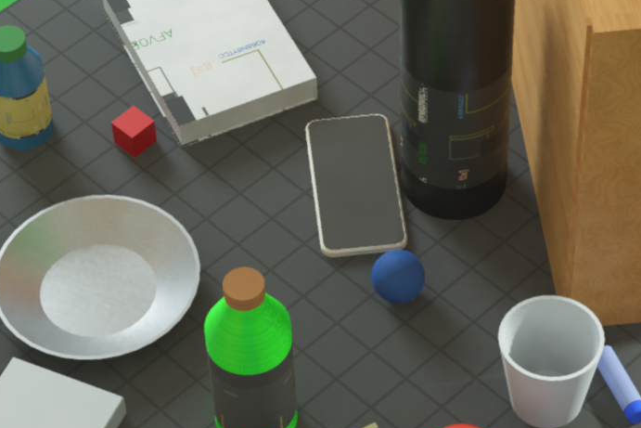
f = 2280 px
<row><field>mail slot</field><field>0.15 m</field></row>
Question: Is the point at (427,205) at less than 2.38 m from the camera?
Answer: Yes.

